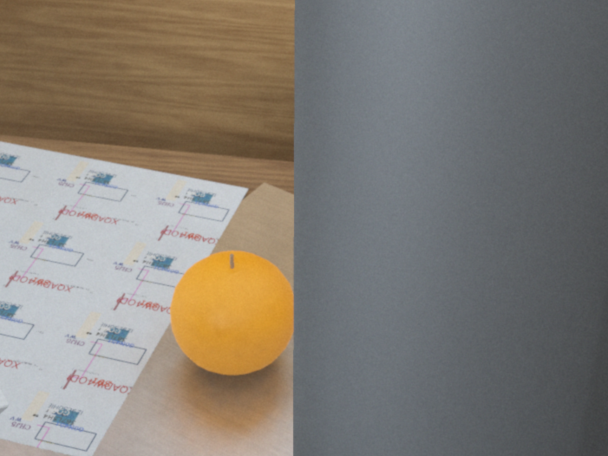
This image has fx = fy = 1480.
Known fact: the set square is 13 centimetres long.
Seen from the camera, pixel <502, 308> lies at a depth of 27 centimetres.
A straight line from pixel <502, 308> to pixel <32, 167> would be 92 centimetres long.
